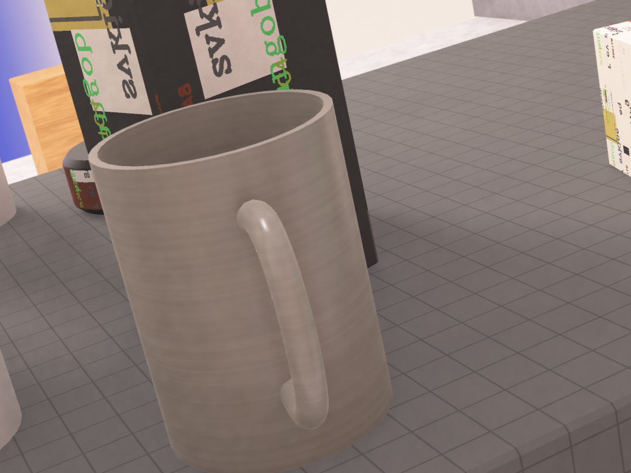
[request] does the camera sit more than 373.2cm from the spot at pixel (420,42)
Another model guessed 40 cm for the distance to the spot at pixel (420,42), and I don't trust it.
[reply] yes
